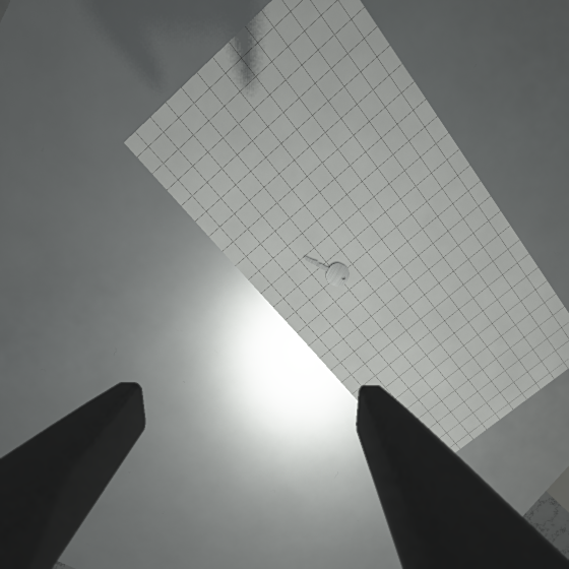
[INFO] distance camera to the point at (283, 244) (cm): 36.2
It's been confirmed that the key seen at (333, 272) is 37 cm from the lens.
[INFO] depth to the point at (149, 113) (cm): 33.1
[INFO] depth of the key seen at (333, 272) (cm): 37
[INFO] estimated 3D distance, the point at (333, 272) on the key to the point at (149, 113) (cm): 27.5
